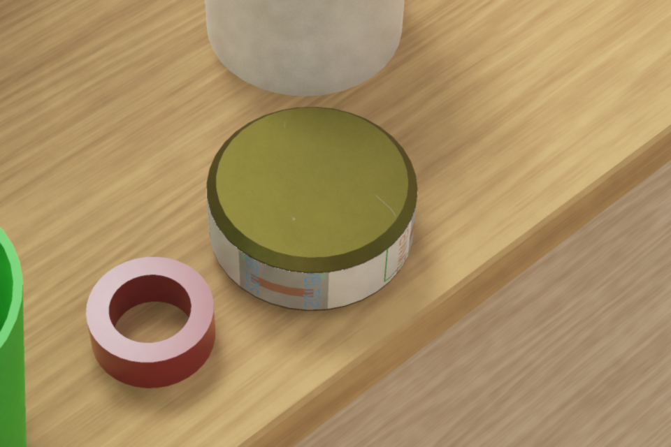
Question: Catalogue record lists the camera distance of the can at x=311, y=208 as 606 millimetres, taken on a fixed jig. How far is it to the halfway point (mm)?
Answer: Going by the figure you gave, it's 303 millimetres.

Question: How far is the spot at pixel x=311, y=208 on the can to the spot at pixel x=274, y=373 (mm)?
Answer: Straight line: 66 millimetres.

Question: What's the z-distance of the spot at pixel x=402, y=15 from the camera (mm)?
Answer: That's 703 millimetres.

